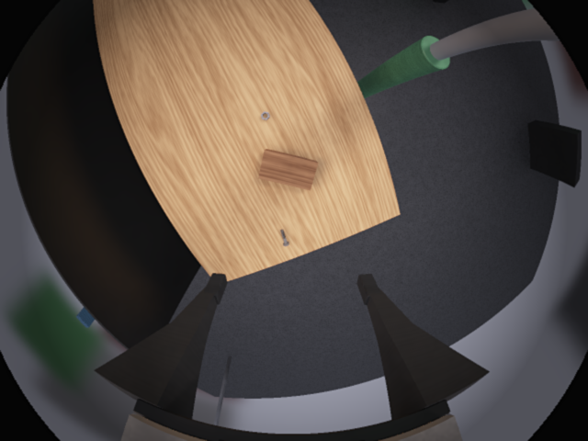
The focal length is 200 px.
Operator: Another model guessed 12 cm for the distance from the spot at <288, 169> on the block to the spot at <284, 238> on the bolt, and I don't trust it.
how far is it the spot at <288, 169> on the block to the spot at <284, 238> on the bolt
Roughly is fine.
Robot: approx. 16 cm
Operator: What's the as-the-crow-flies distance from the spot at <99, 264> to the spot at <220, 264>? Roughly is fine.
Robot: approx. 35 cm
